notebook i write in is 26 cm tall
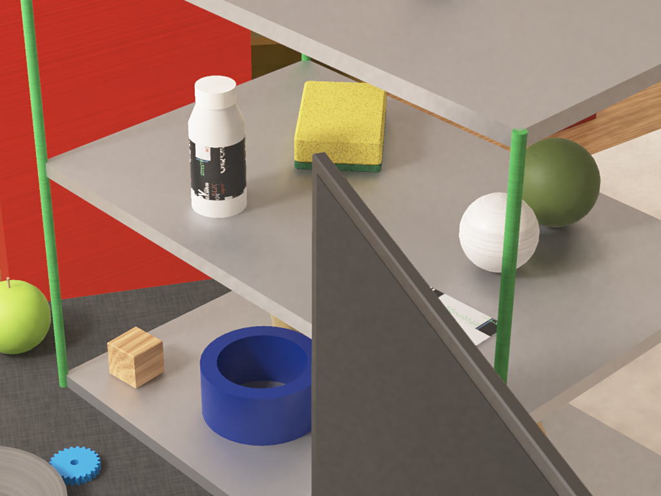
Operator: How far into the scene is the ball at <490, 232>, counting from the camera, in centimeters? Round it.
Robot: 109 cm
